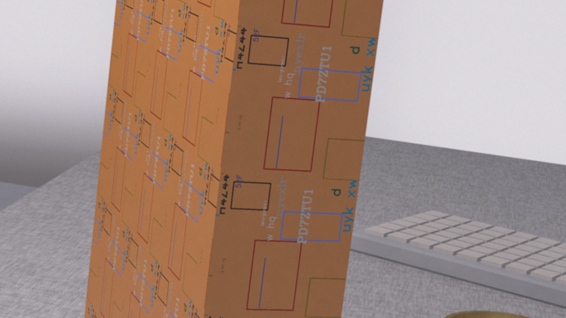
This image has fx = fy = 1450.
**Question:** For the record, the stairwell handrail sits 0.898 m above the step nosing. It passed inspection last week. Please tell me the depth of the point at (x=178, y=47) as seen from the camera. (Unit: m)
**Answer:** about 0.591 m

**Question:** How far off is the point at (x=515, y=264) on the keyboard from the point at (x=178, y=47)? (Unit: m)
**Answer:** about 0.494 m

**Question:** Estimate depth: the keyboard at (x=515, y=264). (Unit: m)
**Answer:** about 1.023 m

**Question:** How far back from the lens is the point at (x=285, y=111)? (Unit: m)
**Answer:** about 0.531 m

